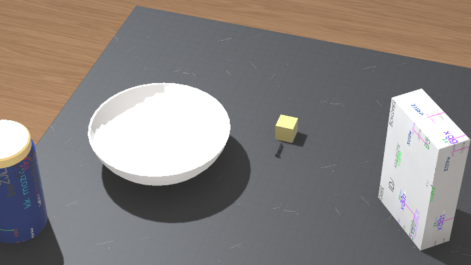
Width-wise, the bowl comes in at 18.4 cm.
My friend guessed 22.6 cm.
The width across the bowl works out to 18.4 cm.
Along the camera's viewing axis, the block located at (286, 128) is 136.2 cm out.
